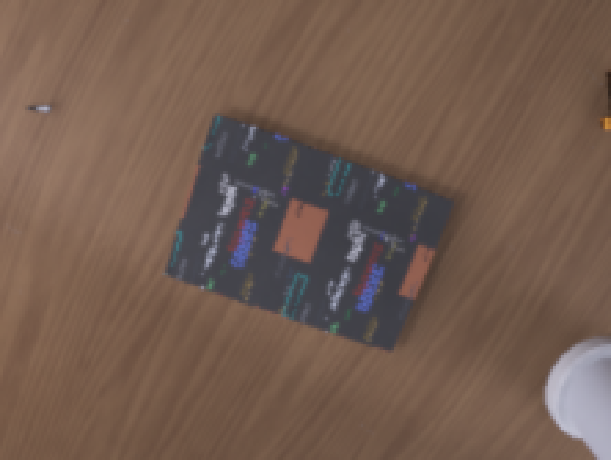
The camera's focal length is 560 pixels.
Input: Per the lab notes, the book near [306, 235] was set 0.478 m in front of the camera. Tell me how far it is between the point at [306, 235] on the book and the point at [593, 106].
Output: 0.286 m
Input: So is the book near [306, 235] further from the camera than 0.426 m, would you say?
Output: Yes
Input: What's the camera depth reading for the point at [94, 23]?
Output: 0.457 m
